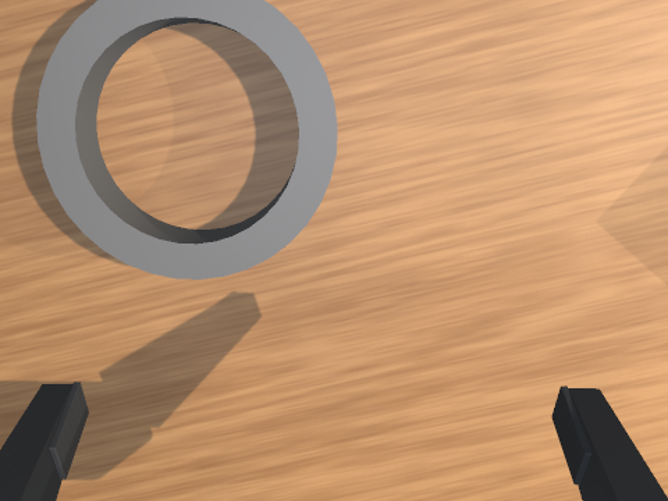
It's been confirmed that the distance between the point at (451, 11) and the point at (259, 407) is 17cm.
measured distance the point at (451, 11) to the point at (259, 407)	17cm
